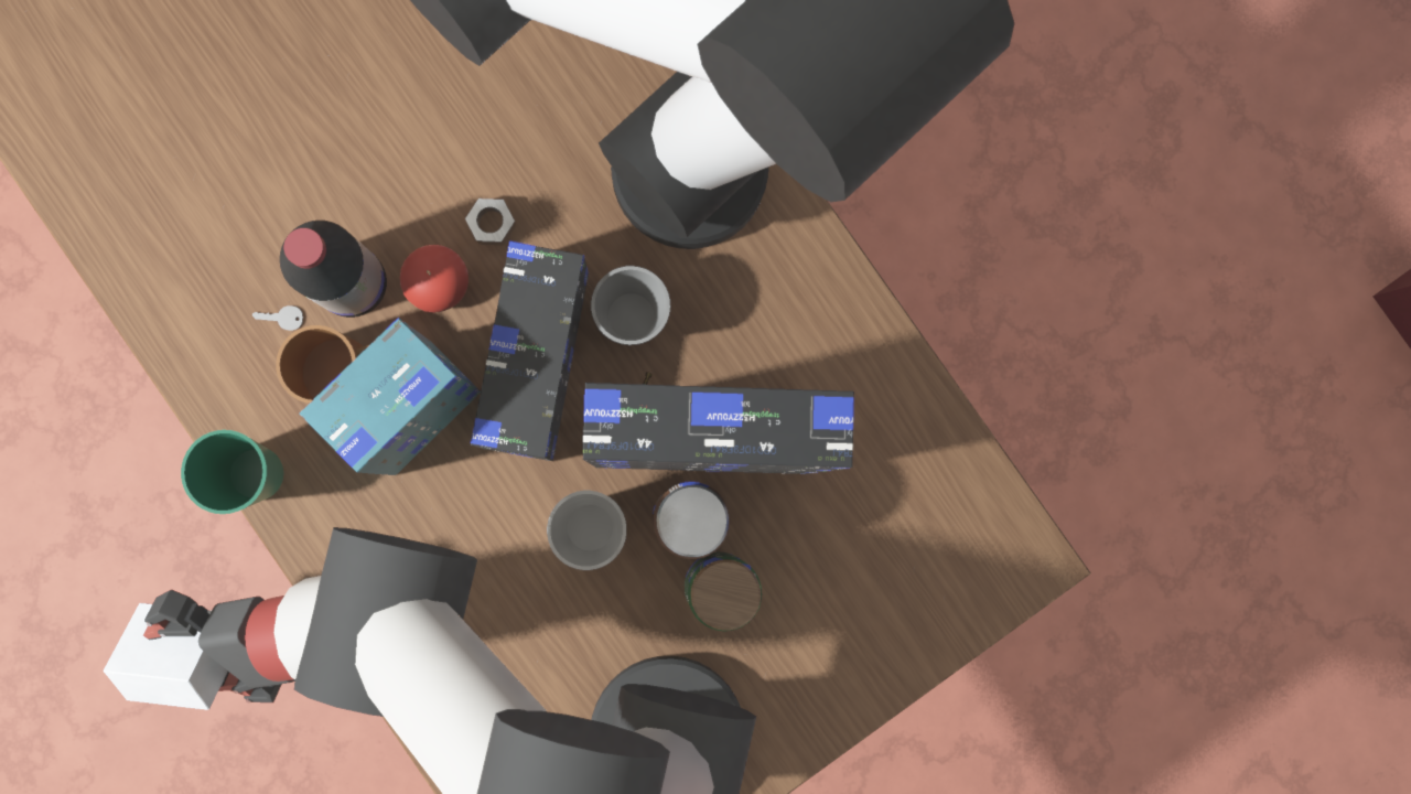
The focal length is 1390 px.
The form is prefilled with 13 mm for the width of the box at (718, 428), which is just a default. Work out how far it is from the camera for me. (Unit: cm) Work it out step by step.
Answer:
Actual size ≈ 6.0 cm
Edges: (717, 471), (719, 387)
Size in the image = √((719 − 717)² + (471 − 387)²) = 84 px
Depth = focal length × actual size / size in the image = 1390 × 6.0 / 84 = 99.3 cm
